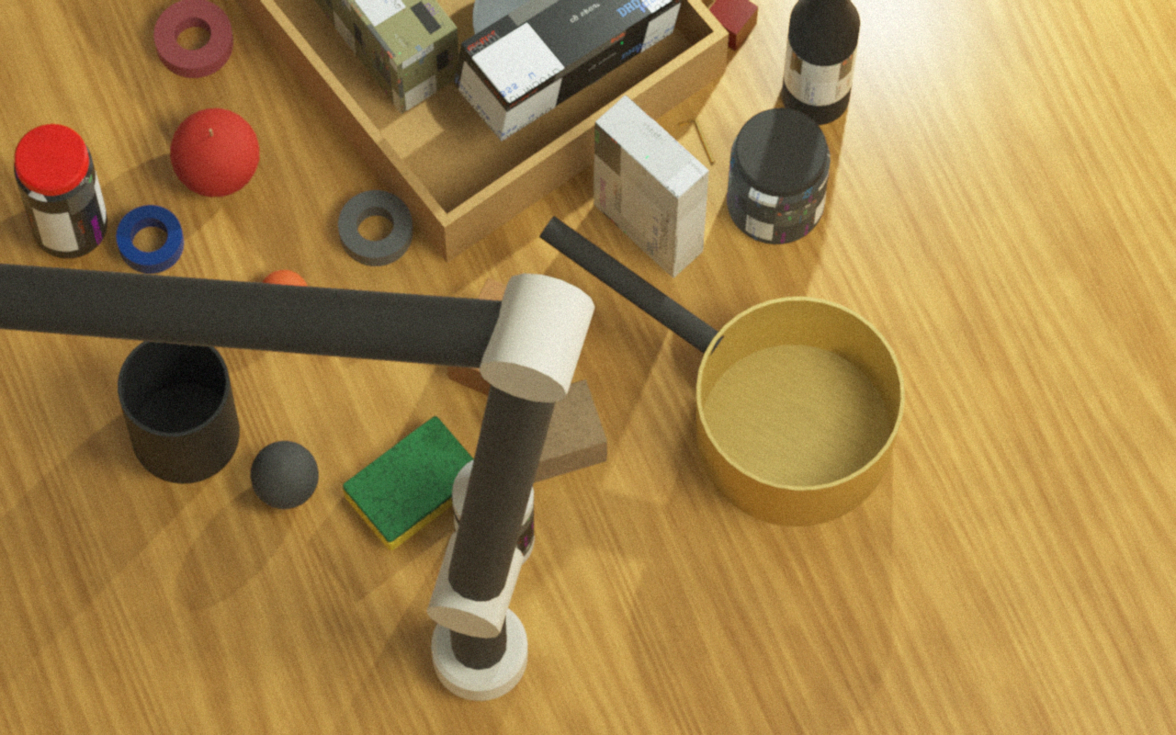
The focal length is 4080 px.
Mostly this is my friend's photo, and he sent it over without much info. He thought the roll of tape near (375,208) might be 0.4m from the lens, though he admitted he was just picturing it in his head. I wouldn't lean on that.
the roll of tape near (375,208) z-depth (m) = 3.5
